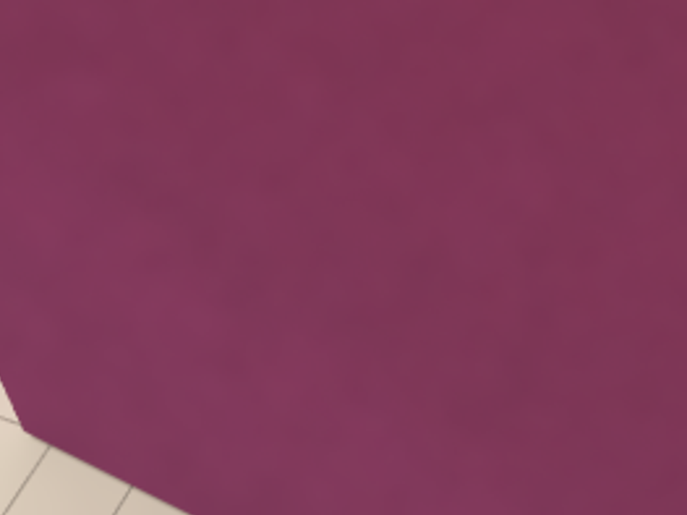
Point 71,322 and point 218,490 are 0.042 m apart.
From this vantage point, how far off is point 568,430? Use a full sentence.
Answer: In camera coordinates, point 568,430 has a depth of 0.225 m.
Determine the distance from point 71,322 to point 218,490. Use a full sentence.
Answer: The Euclidean distance from point 71,322 to point 218,490 measures 0.042 m.
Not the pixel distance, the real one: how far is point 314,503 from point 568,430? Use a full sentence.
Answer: As the crow flies, point 314,503 to point 568,430 is 0.075 m.
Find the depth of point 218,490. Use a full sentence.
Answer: The camera sees point 218,490 at a depth of 0.309 m.
